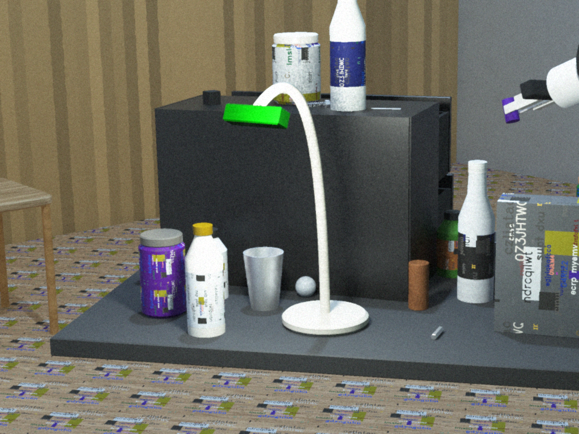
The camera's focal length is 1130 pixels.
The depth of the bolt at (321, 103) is 1.93 m.
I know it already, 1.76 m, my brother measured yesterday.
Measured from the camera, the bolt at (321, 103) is 1.76 m away.
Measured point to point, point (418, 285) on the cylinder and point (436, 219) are 0.21 m apart.
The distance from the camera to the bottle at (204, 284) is 1.55 m.
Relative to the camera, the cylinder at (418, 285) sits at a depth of 1.66 m.
